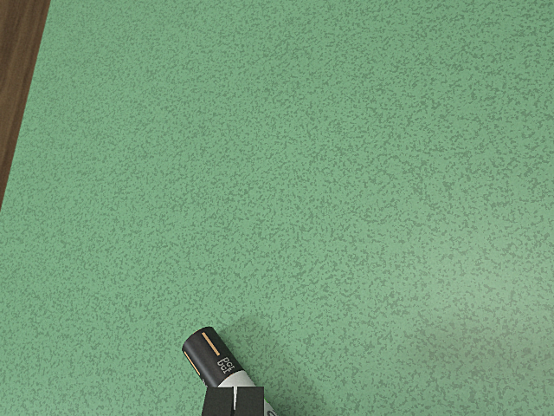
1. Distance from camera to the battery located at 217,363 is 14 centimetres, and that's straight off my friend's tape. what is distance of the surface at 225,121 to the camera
18.7 centimetres
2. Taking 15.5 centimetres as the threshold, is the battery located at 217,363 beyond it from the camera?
no
